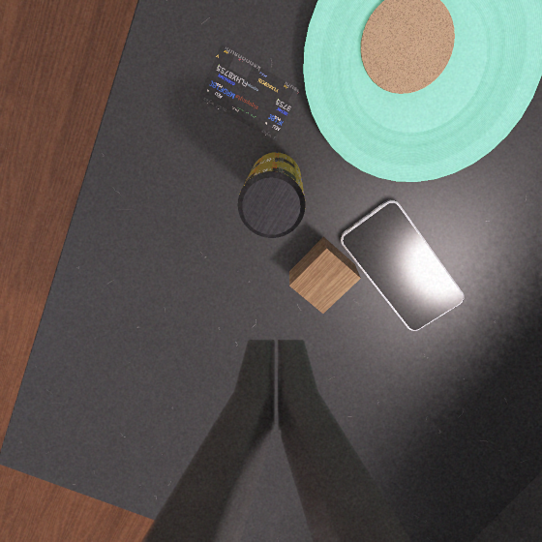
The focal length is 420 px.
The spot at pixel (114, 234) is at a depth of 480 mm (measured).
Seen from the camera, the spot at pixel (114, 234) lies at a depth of 480 mm.
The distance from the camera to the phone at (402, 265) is 472 mm.
